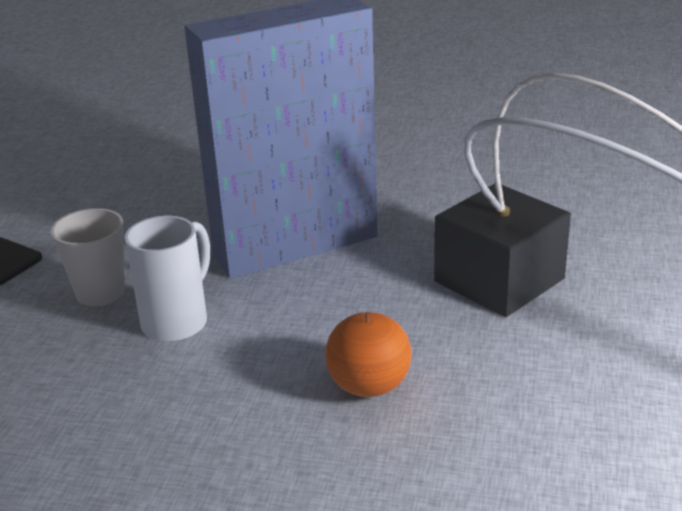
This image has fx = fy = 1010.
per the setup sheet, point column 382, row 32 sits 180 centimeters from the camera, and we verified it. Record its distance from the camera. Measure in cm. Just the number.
180
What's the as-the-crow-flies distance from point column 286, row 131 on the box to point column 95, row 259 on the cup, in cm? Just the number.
24.2
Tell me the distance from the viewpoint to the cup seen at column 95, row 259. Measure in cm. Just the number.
106.1
